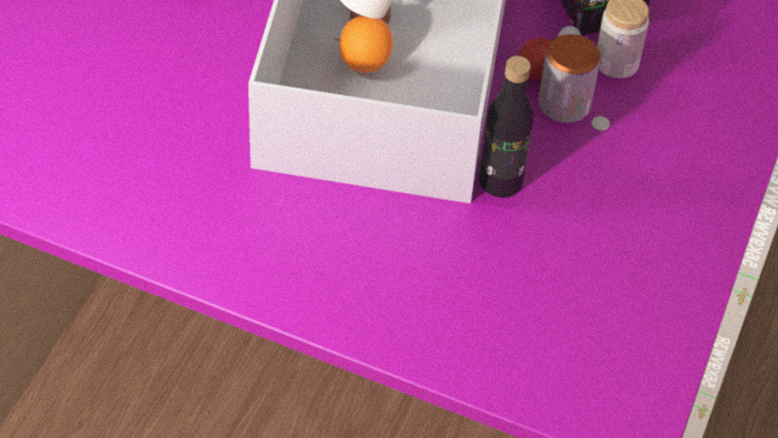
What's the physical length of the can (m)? Along its longest axis, the can measures 0.12 metres.
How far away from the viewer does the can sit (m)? The can has a depth from the camera of 2.26 metres.
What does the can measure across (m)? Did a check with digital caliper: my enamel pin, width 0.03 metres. Width-wise, the can comes in at 0.07 metres.
